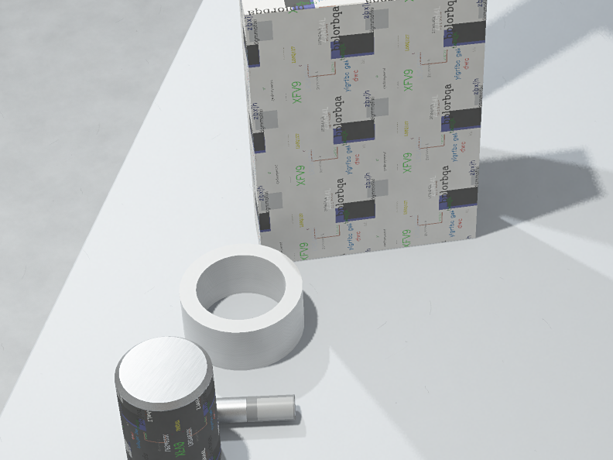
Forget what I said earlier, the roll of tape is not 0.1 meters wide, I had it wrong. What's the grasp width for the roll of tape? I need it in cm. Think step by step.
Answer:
Distance ≈ 141.9 cm
Endpoints: (181, 310), (303, 303)
Size in pixels = √((303 - 181)² + (310 - 303)²) = 122 px
Focal length ≈ 1690 px
Physical size = distance × size in pixels / focal length = 141.9 × 122 / 1690 = 10.2 cm
